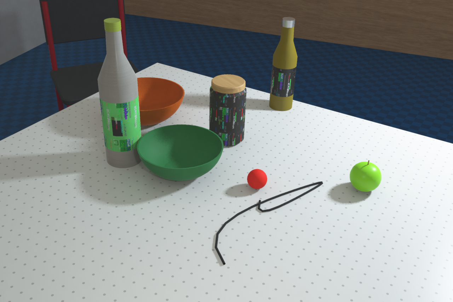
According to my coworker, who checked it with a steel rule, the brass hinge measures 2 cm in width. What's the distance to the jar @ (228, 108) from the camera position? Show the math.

Physical size ≈ 7.7 cm
Opposite edges: (209, 109), (245, 111)
Apparent size = √((245 - 209)² + (111 - 109)²) = 36 px
Focal length ≈ 500 px
Depth = focal length × physical size / apparent size = 500 × 7.7 / 36 = 106.9 cm
